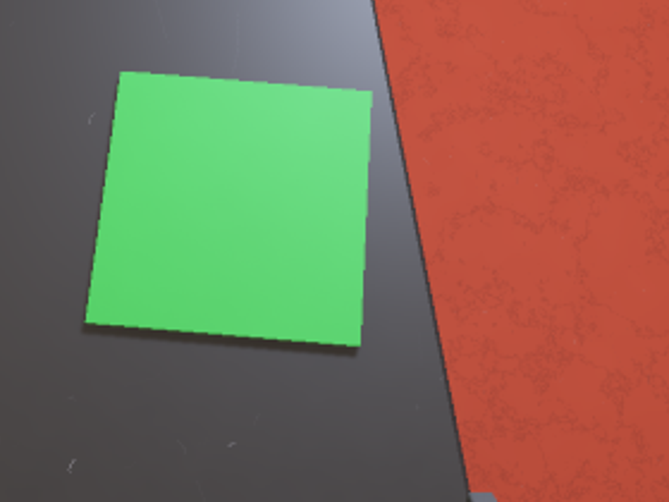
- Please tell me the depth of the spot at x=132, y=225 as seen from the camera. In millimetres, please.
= 270
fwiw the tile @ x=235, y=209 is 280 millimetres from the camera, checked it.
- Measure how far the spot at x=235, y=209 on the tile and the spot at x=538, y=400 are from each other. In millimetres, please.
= 1047
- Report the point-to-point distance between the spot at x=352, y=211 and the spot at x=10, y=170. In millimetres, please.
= 126
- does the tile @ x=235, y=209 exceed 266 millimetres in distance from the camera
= Yep.
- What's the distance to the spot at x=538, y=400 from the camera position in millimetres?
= 1242
